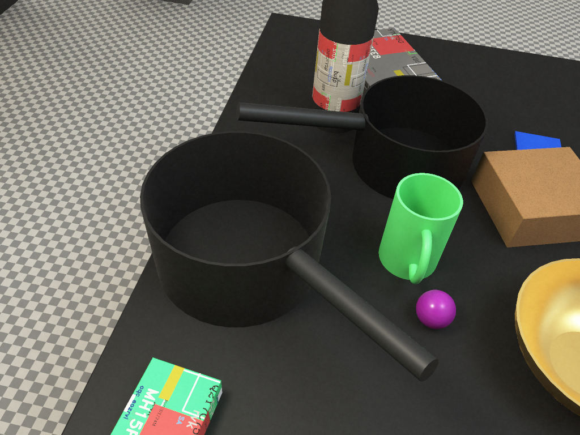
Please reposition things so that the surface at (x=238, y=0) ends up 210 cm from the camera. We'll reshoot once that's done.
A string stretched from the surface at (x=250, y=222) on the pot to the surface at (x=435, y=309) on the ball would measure 25 cm.
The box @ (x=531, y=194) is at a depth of 67 cm.
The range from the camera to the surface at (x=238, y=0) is 262 cm.
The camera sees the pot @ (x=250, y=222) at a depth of 68 cm.
